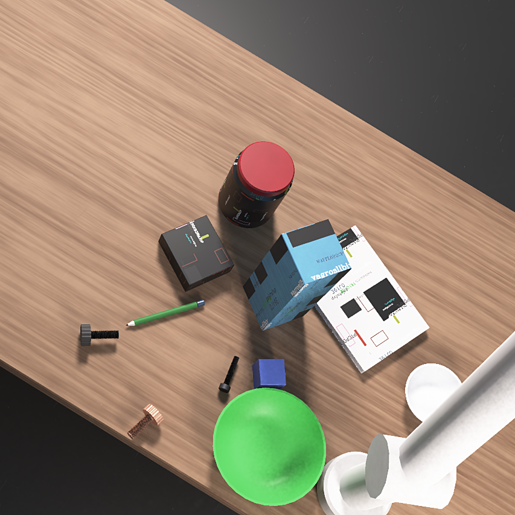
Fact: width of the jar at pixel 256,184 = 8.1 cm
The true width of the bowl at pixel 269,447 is 14.9 cm.
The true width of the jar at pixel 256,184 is 8.1 cm.
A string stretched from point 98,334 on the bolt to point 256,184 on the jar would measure 28.9 cm.
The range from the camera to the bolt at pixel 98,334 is 119.3 cm.
